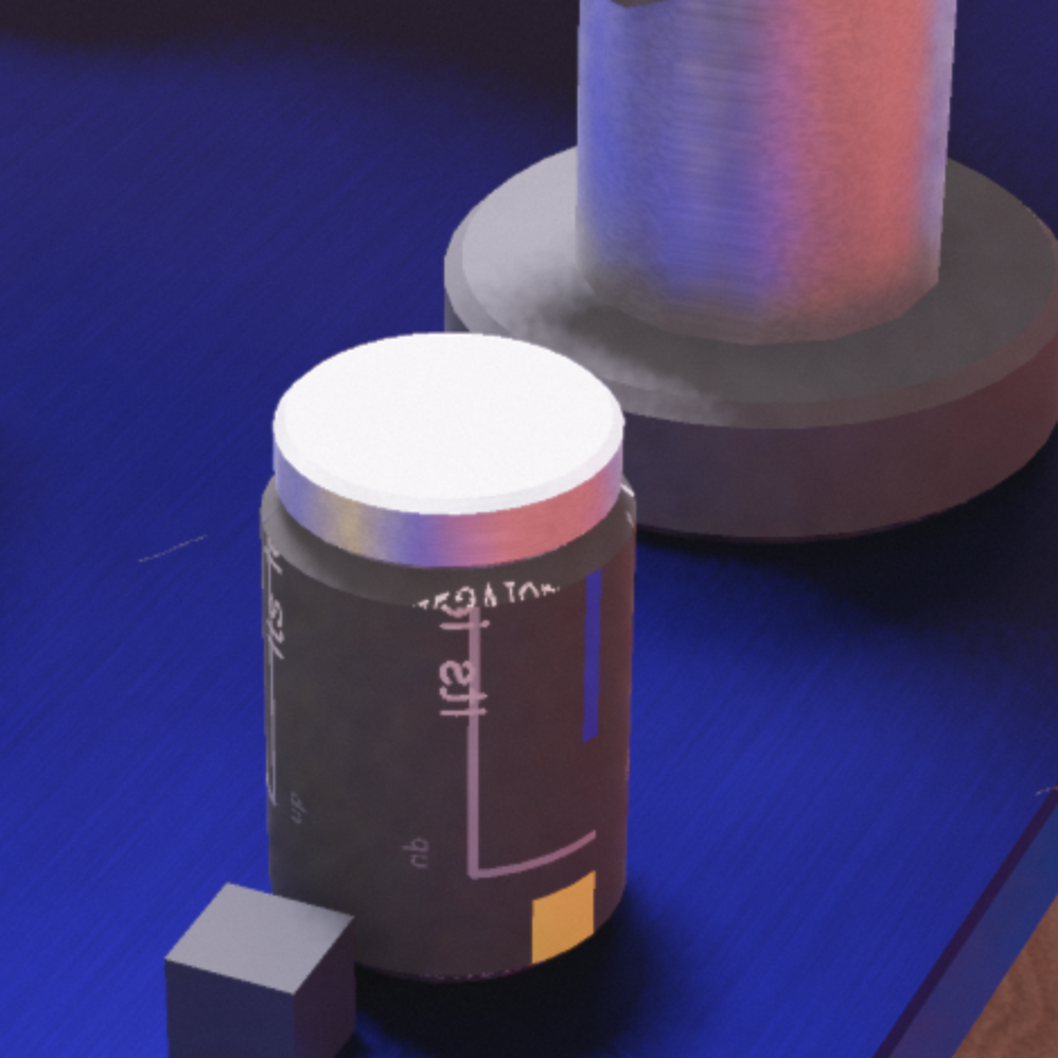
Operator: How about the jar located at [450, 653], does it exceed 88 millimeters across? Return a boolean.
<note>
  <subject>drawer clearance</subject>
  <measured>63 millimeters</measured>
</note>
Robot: False.
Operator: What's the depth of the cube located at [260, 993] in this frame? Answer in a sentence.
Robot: That's 890 millimeters.
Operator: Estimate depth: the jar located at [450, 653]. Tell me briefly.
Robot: 883 millimeters, roughly.
